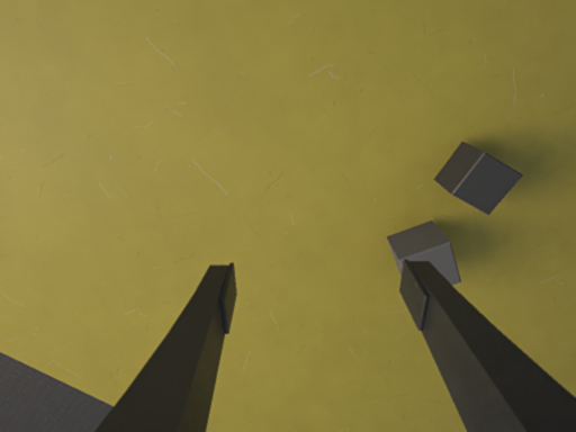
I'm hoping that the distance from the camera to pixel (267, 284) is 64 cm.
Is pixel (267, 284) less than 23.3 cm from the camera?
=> no
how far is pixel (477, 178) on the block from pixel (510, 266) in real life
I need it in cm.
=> 11.2
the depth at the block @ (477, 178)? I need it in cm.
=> 22
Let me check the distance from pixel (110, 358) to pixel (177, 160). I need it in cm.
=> 21.9
